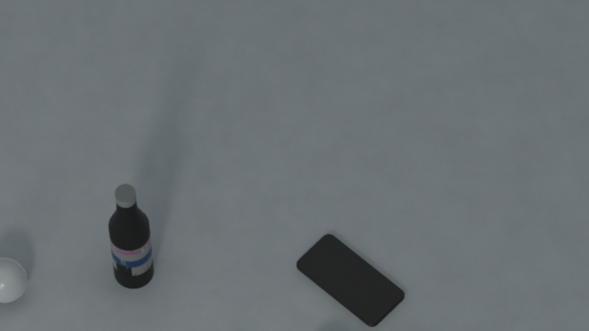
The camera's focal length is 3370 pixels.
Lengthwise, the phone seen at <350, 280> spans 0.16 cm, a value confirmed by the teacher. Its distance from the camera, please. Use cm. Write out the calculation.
0.16 cm can't be right, so I'll go by the picture.
True span ~ 15.9 cm
Edges: (310, 248), (390, 311)
Span in pixels = sqrt((390 - 310)**2 + (311 - 248)**2) = 102 px
Distance = focal length * true span / span in pixels = 3370 * 15.9 / 102 = 525.3 cm
